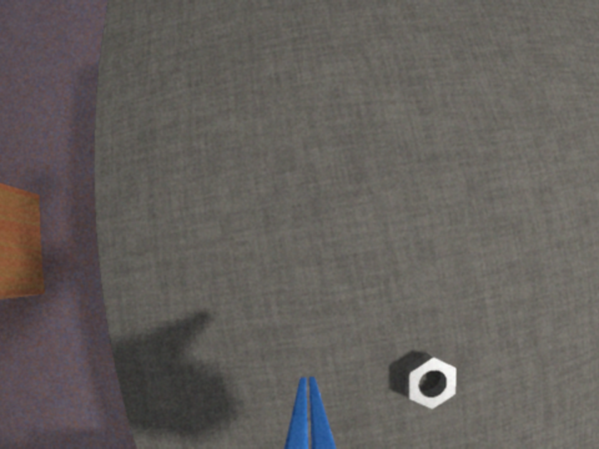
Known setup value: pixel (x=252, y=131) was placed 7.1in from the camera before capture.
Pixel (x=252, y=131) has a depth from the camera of 7.1in.
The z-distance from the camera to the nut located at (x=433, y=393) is 5.9in.
